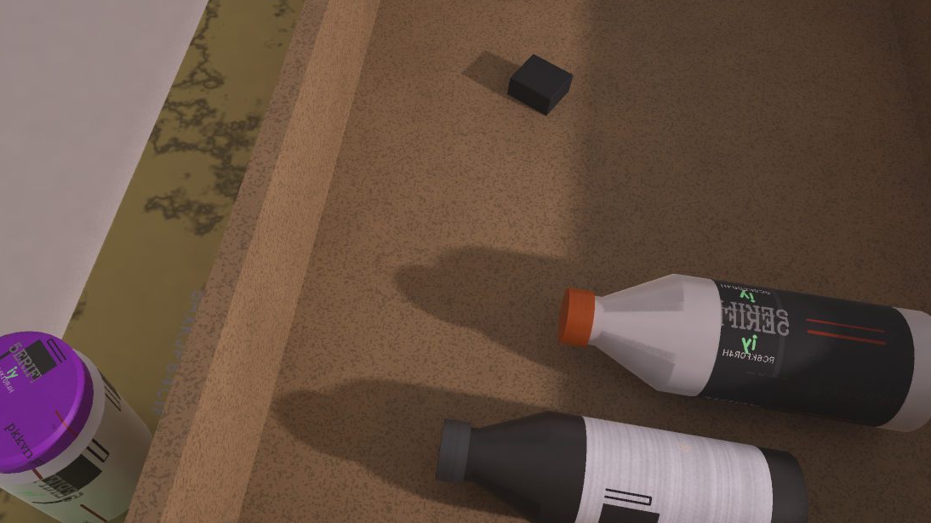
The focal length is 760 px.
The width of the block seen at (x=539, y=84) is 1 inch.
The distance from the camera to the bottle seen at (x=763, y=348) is 10.3 inches.
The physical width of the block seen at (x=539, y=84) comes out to 1 inch.
